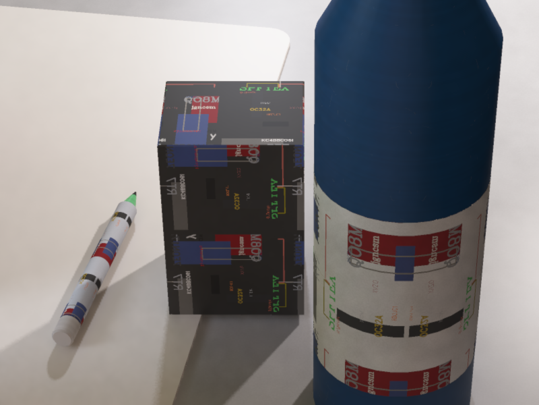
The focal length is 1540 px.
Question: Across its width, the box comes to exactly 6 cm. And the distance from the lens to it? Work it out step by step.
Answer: Actual size = 6.0 cm (your figure)
Edge pixels: (161, 198), (304, 198)
Apparent size = 304 - 161 = 143 px
Distance = focal length * actual size / apparent size = 1540 * 6.0 / 143 = 64.6 cm
